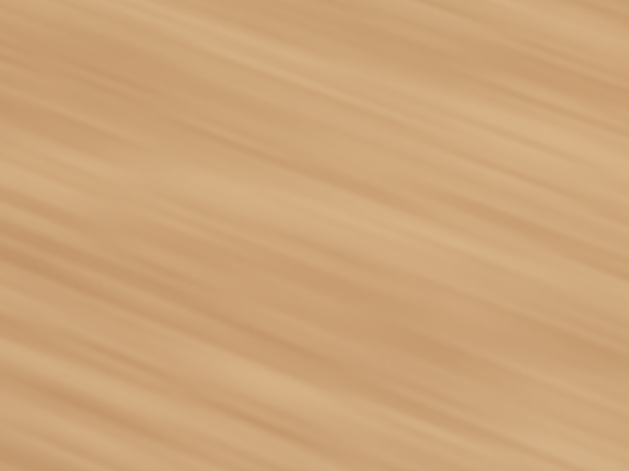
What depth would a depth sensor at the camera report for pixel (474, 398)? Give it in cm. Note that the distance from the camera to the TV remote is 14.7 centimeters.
23.2 centimeters
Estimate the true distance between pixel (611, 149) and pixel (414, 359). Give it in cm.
5 centimeters
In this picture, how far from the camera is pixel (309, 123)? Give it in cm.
25.1 centimeters
